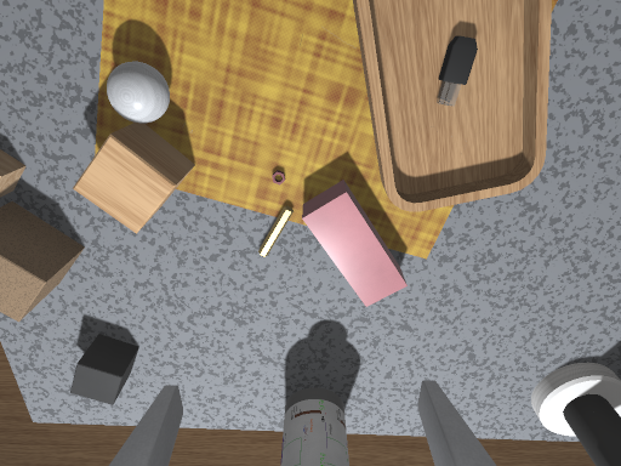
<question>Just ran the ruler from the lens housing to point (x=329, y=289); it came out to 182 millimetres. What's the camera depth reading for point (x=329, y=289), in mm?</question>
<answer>182 millimetres, going by the figure you gave.</answer>
